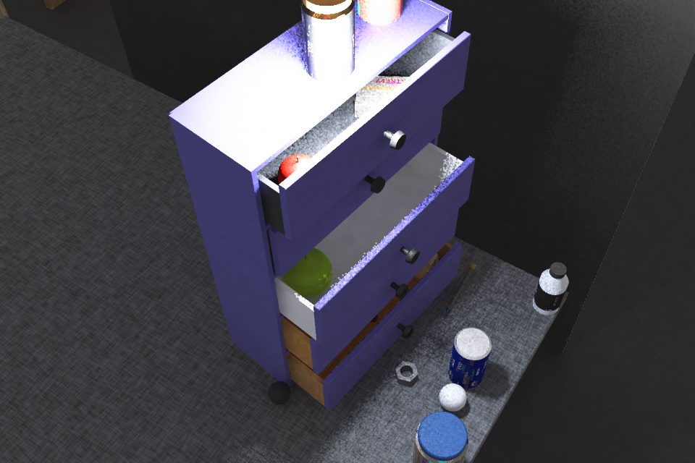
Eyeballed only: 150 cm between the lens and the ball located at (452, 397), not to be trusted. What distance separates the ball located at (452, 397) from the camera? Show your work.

True size ~ 4.8 cm
Edges: (443, 406), (462, 388)
Size in the image = sqrt((462 - 443)**2 + (406 - 388)**2) = 26 px
Focal length ~ 750 px
Depth = focal length * true size / size in the image = 750 * 4.8 / 26 = 138.5 cm
